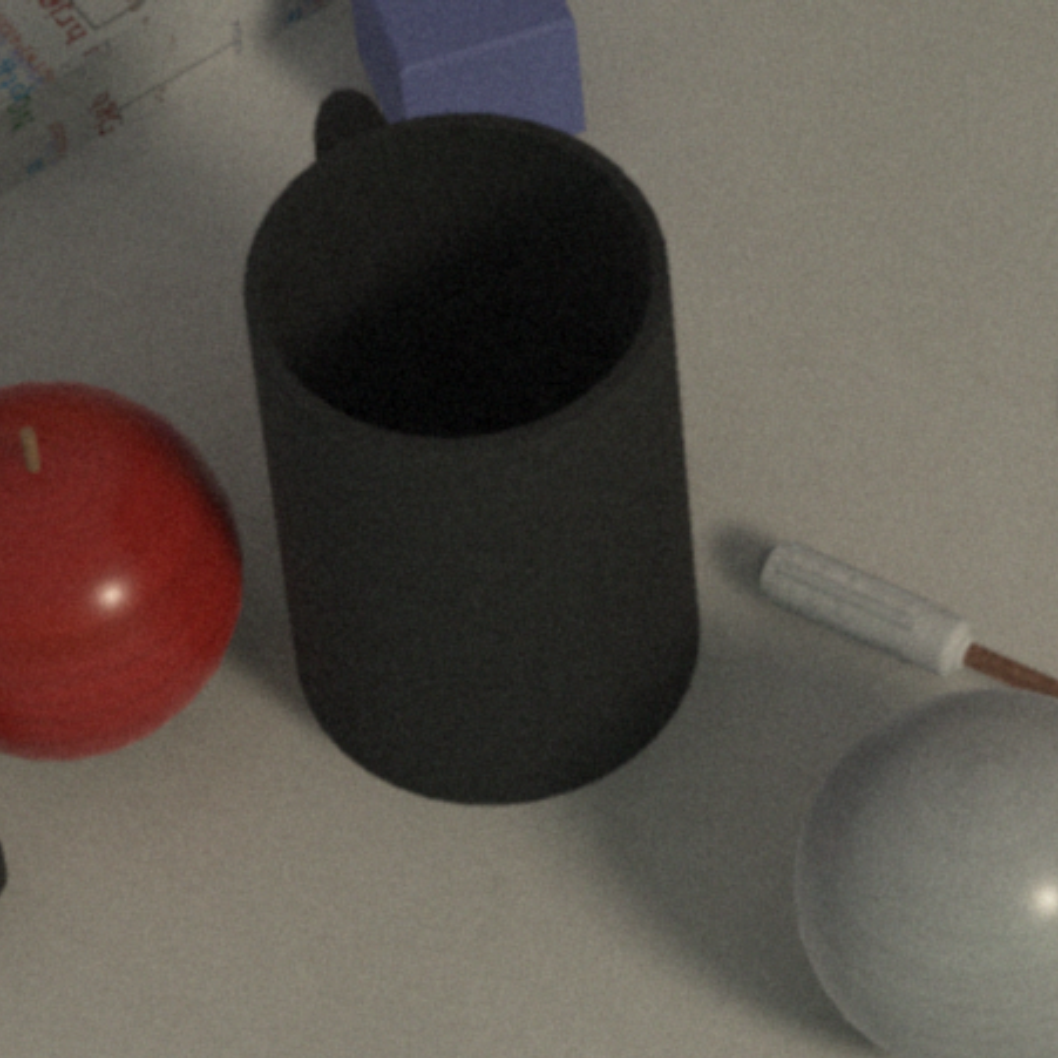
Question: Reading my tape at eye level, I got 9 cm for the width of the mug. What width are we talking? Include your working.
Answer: True span ≈ 9.0 cm (given)
There's nothing to calculate: the width is 9.0 cm.
